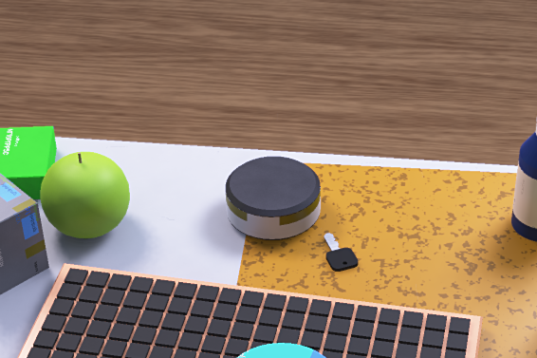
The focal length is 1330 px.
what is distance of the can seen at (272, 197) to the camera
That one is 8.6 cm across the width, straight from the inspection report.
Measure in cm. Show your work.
Actual span = 8.6 cm (from the question)
Endpoints: (226, 197), (320, 197)
Span in pixels = 320 - 226 = 94 px
Distance from the camera = focal length * actual span / span in pixels = 1330 * 8.6 / 94 = 121.7 cm
